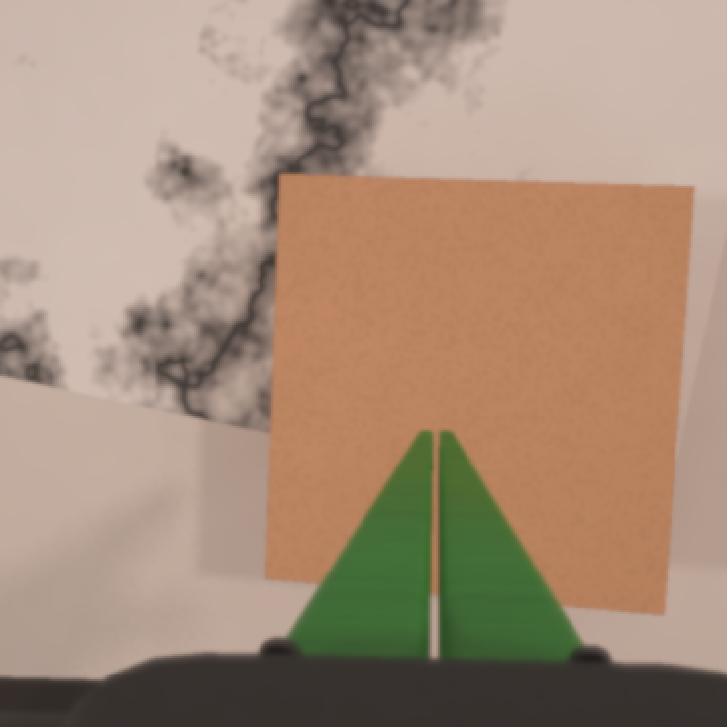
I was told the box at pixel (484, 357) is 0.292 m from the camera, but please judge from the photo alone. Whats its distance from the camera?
around 0.239 m

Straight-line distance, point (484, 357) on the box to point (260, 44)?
around 0.172 m

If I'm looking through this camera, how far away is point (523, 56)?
around 0.281 m

